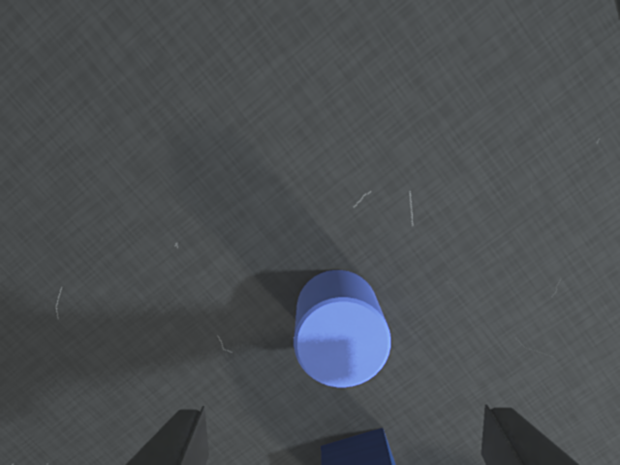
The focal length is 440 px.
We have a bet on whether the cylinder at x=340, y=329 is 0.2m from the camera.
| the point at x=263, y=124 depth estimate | 0.17m. |
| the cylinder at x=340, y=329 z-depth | 0.15m. |
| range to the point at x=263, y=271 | 0.18m. |
